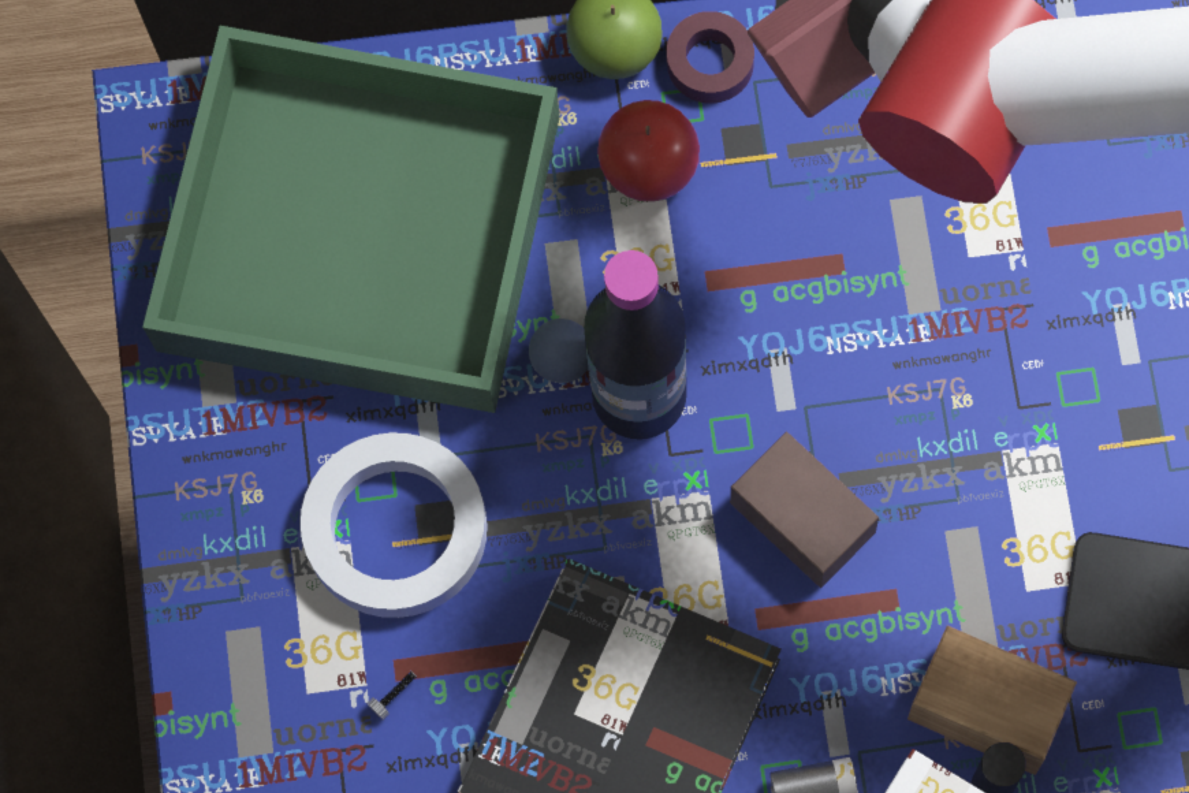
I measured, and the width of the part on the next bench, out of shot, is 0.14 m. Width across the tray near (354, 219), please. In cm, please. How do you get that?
Depth ≈ 193.5 cm
Edges: (179, 186), (529, 251)
Apparent size = √((529 − 179)² + (251 − 186)²) = 356 px
Focal length ≈ 3090 px
True size = depth × apparent size / focal length = 193.5 × 356 / 3090 = 22.3 cm
